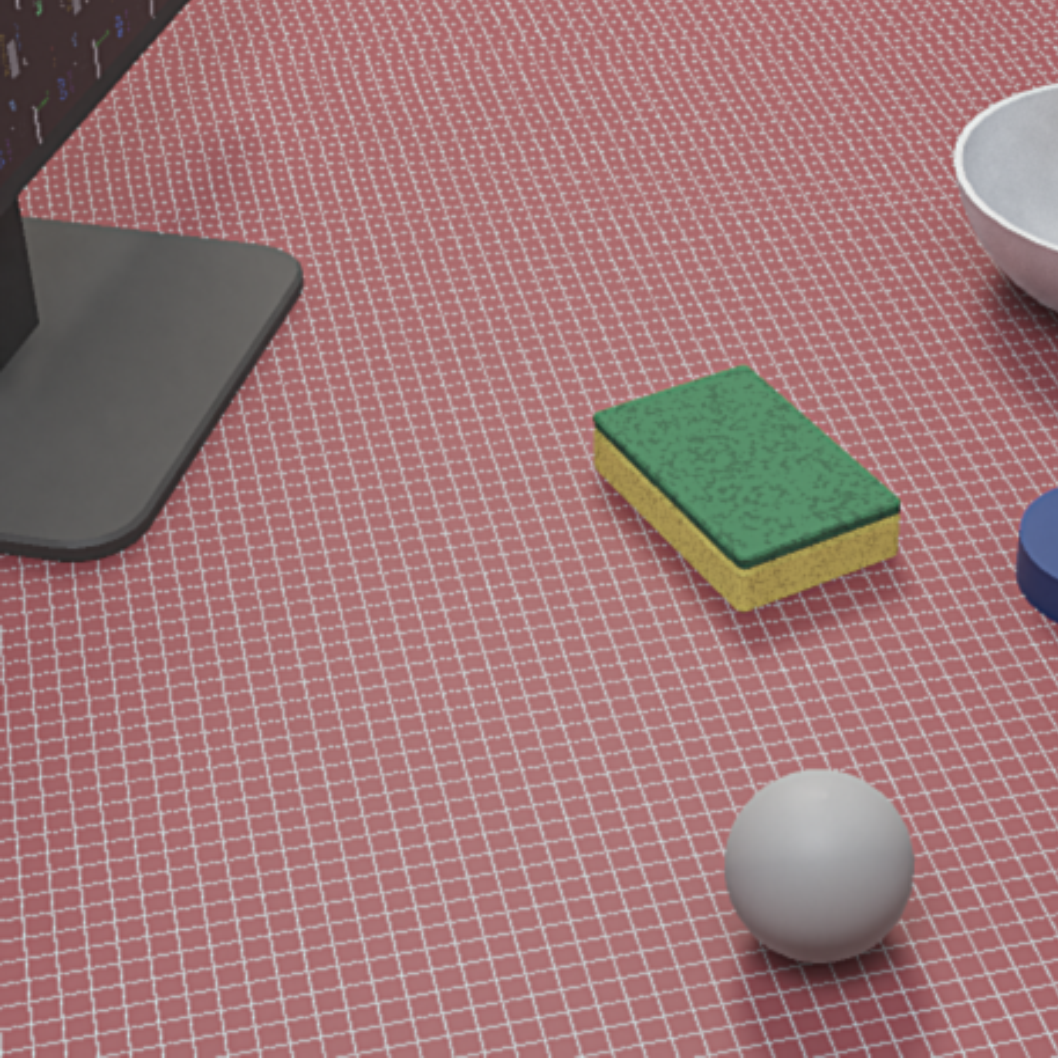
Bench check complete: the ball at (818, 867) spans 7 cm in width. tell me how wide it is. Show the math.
Actual span = 7.0 cm (given)
There's nothing to calculate: the width is 7.0 cm.
